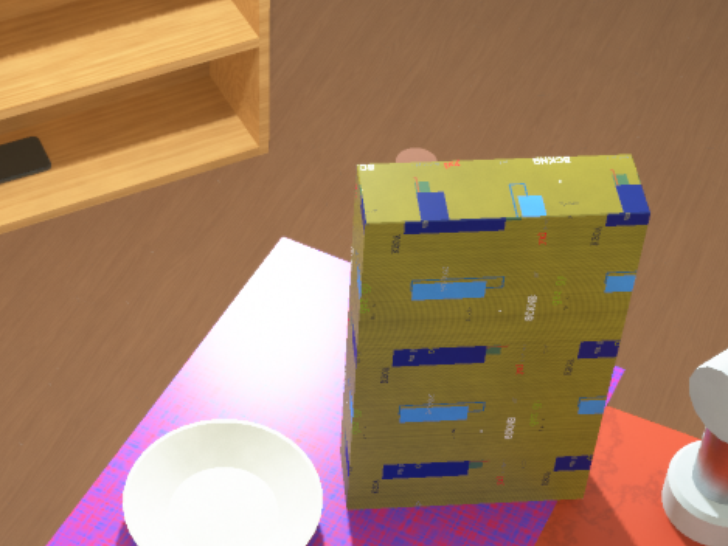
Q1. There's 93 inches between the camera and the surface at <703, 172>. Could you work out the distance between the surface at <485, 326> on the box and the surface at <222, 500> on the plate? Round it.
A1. 10 inches

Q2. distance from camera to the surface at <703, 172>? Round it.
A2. 93 inches

